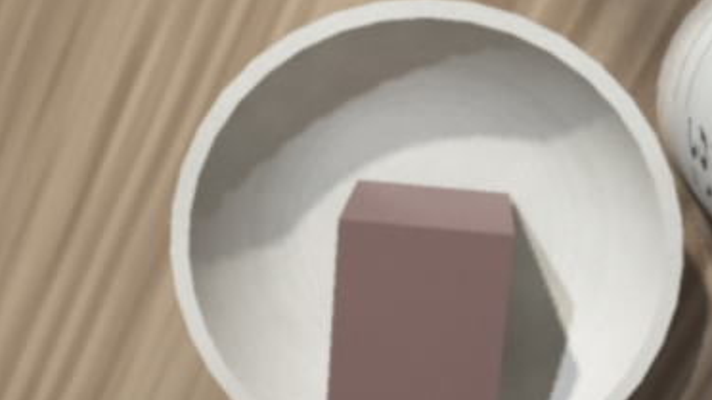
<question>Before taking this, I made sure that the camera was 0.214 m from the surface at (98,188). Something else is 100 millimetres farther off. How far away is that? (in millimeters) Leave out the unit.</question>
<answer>314</answer>
